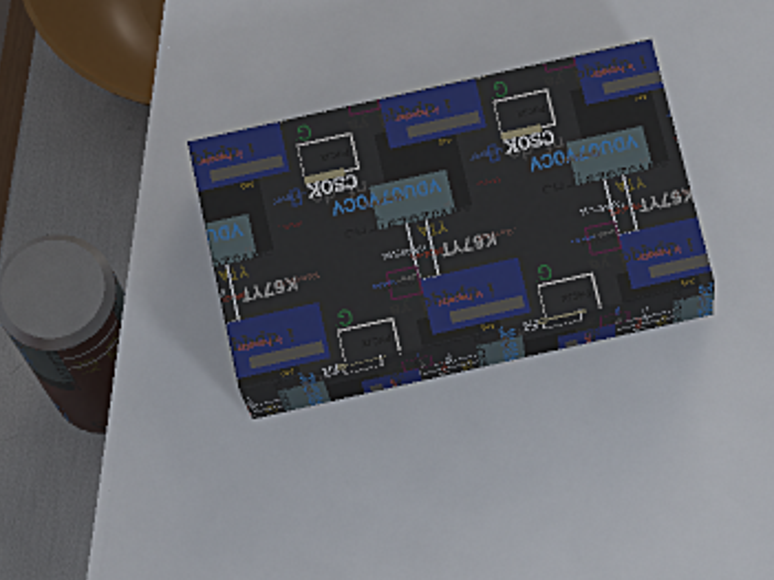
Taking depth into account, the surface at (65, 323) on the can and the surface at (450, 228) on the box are 27 cm apart.
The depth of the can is 126.9 cm.
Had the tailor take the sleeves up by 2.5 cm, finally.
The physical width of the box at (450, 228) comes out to 10.3 cm.
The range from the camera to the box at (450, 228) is 106.7 cm.
